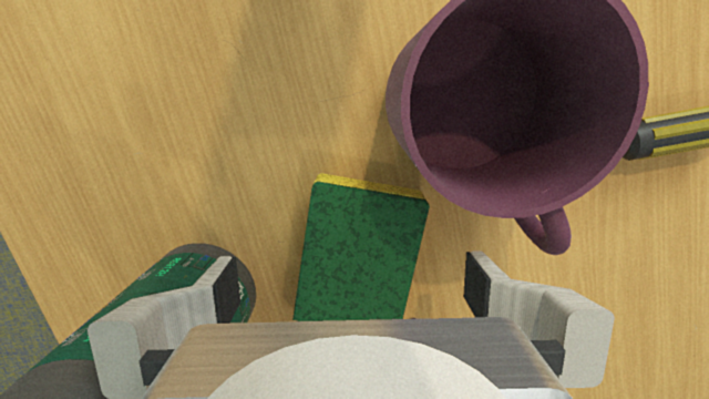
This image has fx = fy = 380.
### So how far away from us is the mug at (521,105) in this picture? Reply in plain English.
Seen from the camera, the mug at (521,105) lies at a depth of 209 mm.

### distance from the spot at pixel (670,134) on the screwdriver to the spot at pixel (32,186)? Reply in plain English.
As the crow flies, the spot at pixel (670,134) on the screwdriver to the spot at pixel (32,186) is 360 mm.

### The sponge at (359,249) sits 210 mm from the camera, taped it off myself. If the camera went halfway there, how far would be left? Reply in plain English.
Going by the figure you gave, it's 105 mm.

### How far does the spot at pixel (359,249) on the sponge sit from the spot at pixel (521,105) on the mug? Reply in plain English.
From the spot at pixel (521,105) on the mug to the spot at pixel (359,249) on the sponge it is 120 mm.

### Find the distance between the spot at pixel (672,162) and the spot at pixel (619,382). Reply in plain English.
A string stretched from the spot at pixel (672,162) to the spot at pixel (619,382) would measure 155 mm.

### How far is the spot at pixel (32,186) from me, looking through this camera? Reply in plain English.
In camera coordinates, the spot at pixel (32,186) has a depth of 230 mm.

